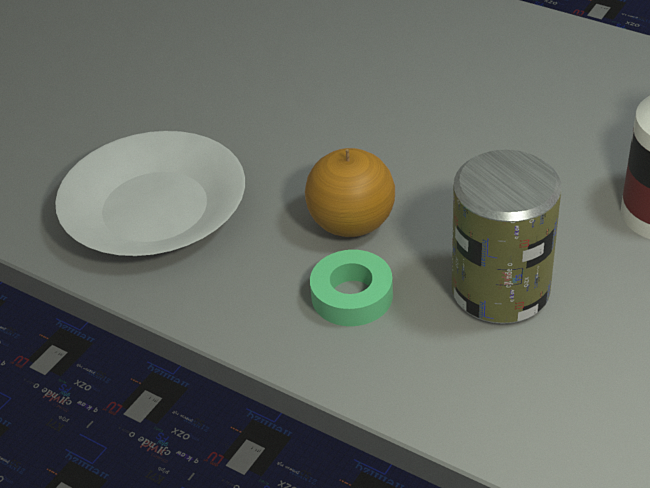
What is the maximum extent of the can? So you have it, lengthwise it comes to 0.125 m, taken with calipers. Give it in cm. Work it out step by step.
Actual size: about 12.5 cm (as stated)
Answer: 12.5 cm
